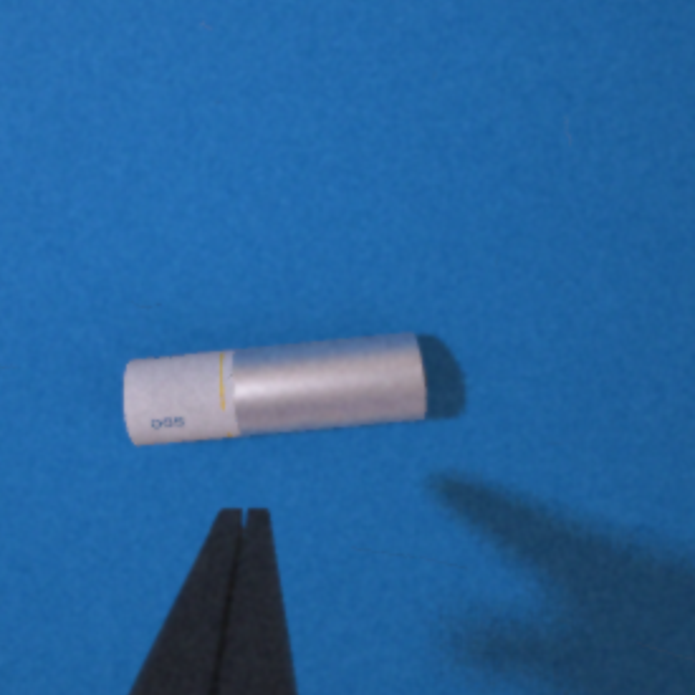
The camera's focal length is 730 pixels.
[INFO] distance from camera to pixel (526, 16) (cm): 16.7
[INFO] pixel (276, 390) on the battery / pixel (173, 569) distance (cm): 7
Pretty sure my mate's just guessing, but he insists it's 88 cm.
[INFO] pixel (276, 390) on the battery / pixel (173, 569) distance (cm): 7
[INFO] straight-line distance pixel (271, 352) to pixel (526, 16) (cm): 9.8
